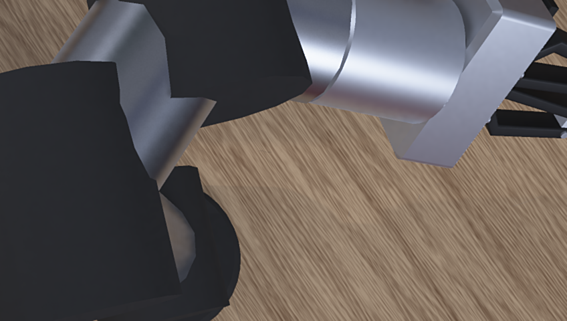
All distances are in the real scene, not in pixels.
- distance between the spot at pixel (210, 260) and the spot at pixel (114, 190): 366 mm.
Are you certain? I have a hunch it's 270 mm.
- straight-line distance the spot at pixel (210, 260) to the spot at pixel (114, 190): 366 mm.
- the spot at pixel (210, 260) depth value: 868 mm.
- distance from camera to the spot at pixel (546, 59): 1031 mm.
